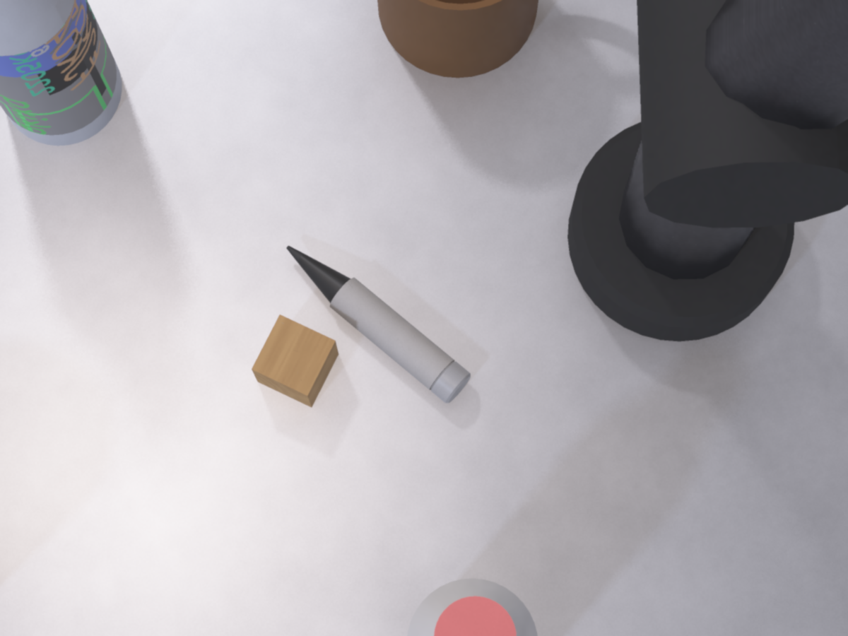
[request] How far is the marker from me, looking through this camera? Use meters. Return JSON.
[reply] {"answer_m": 0.786}
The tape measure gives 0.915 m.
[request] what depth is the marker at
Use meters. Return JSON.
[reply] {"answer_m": 0.915}
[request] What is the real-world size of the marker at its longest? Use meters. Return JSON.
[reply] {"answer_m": 0.124}
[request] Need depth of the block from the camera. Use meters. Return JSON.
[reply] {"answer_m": 0.899}
